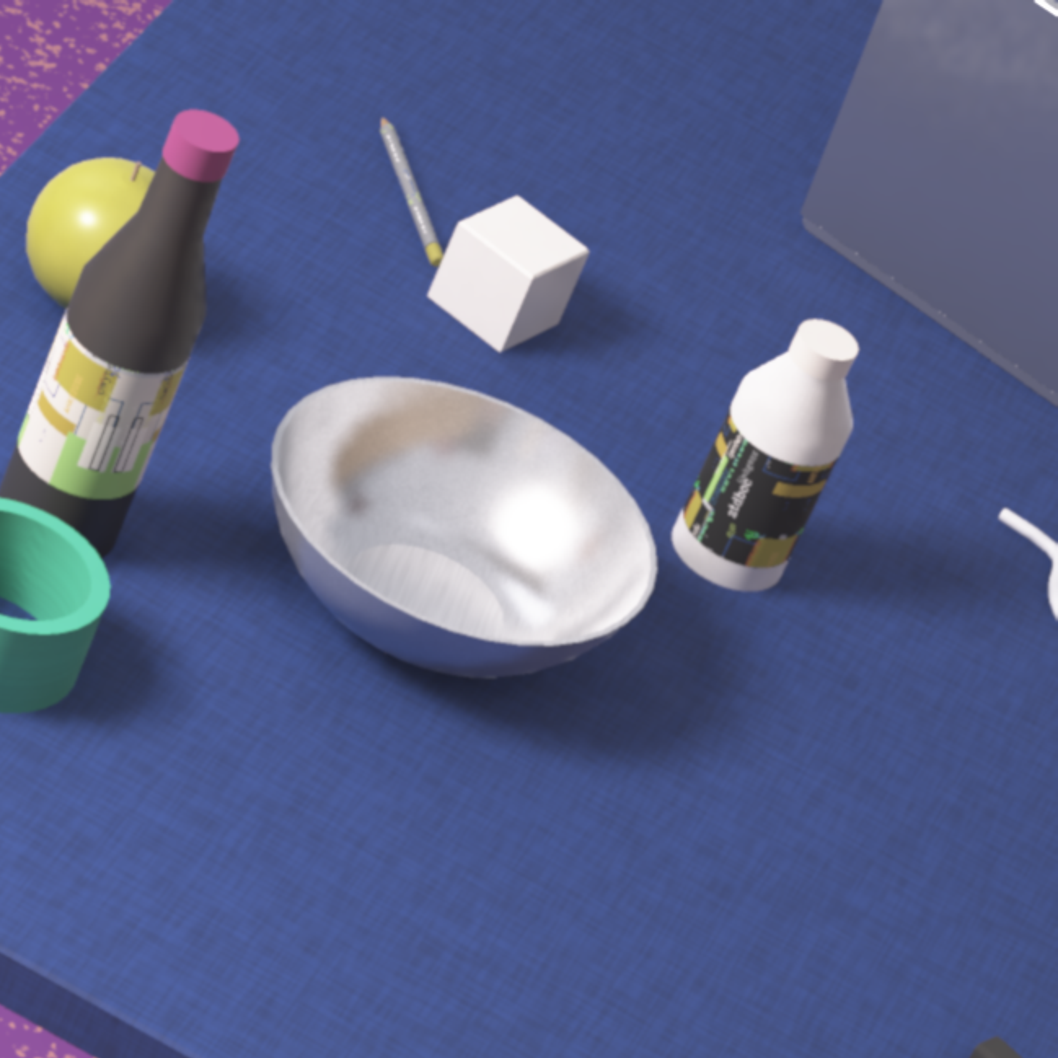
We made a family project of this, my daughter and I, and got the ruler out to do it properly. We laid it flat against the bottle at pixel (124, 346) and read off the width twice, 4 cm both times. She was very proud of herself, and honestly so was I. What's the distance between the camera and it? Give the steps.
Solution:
Actual size ≈ 4.0 cm (your figure)
Edge pixels: (70, 302), (192, 350)
Size in the image = √((192 − 70)² + (350 − 302)²) = 131 px
Focal length ≈ 6100 px
Distance = focal length × actual size / size in the image = 6100 × 4.0 / 131 = 186.3 cm
